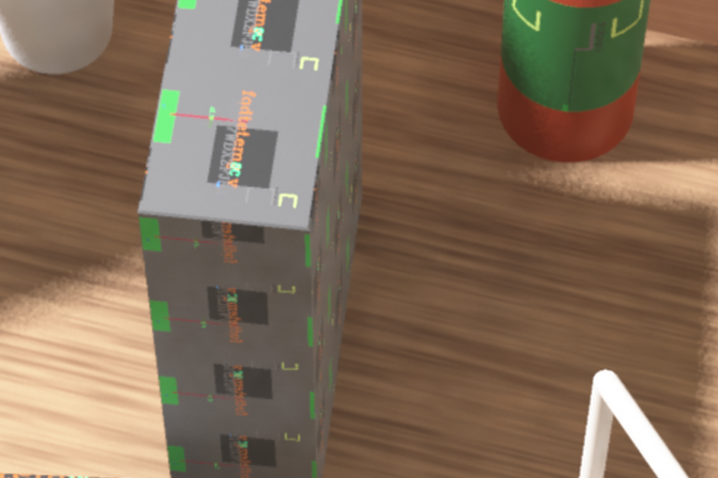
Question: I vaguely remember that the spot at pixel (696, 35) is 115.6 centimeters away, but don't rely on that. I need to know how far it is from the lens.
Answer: 166.6 centimeters

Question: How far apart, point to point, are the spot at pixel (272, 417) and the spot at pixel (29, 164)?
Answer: 21.2 centimeters

